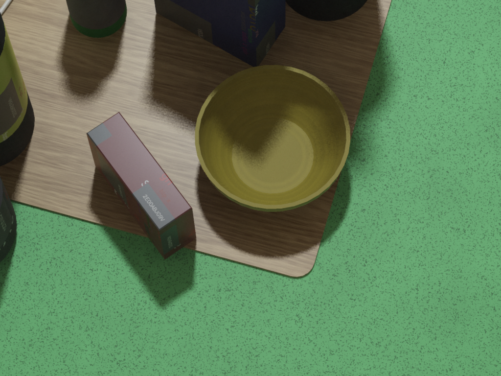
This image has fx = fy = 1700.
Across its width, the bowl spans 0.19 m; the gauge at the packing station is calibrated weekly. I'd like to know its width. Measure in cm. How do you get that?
Physical size ≈ 19.0 cm (from the question)
There's nothing to calculate: the width is 19.0 cm.
